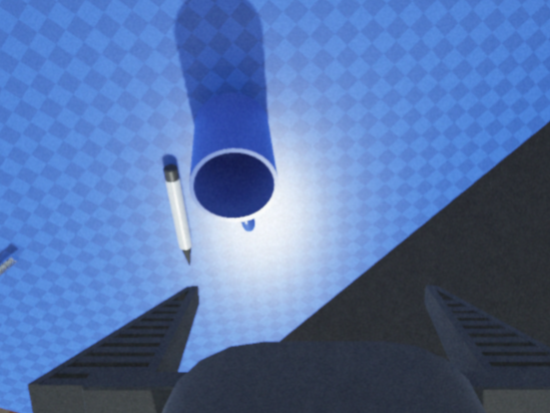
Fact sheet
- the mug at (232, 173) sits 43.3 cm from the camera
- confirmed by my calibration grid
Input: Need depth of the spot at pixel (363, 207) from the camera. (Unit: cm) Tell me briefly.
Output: The depth is 50.9 centimetres.
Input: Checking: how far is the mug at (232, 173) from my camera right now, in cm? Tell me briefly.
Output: The camera is 43.3 centimetres from the mug at (232, 173).
